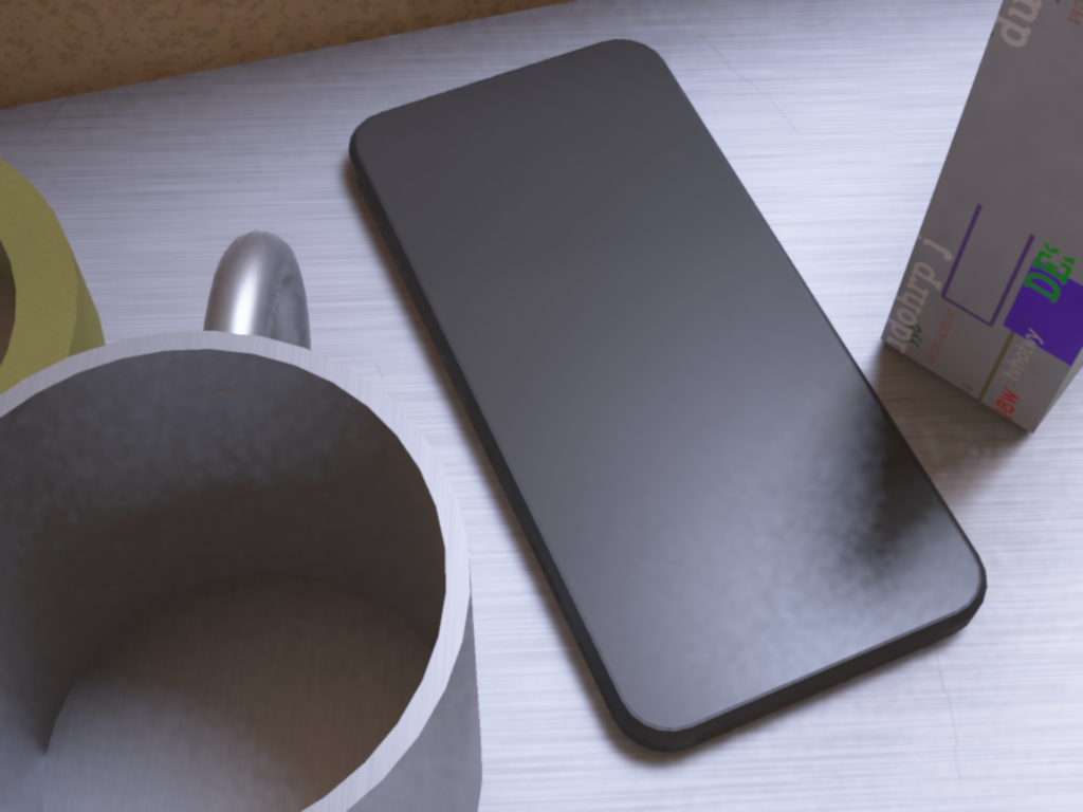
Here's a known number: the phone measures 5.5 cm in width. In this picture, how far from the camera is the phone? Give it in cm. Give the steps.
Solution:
Real size = 5.5 cm (your figure)
Endpoints: (489, 457), (816, 301)
Size in pixels = √((816 − 489)² + (457 − 301)²) = 362 px
Focal length ≈ 1560 px
Depth = focal length × real size ÷ size in pixels = 1560 × 5.5 ÷ 362 = 23.7 cm
